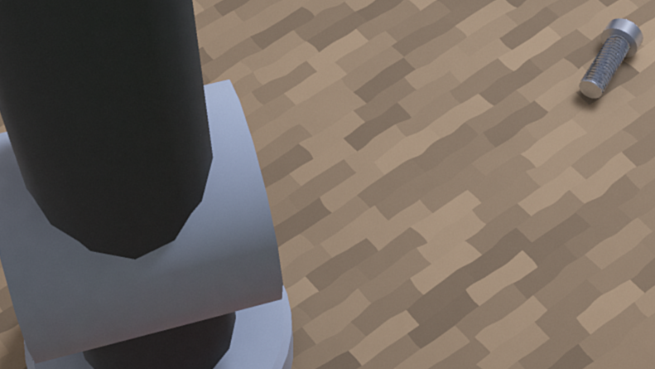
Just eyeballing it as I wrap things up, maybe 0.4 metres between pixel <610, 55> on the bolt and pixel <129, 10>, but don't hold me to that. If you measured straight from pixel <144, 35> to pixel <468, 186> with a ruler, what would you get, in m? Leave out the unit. 0.374
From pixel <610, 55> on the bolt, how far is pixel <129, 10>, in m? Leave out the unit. 0.459
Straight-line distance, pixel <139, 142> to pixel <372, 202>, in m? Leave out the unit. 0.304
